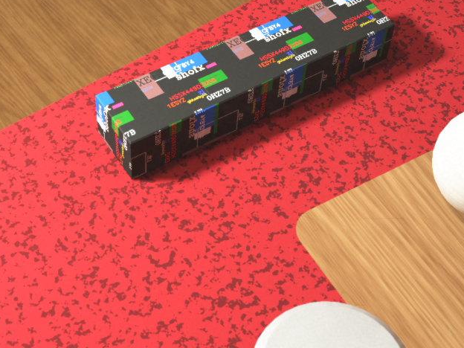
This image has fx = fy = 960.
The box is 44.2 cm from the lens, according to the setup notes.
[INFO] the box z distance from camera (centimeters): 44.2
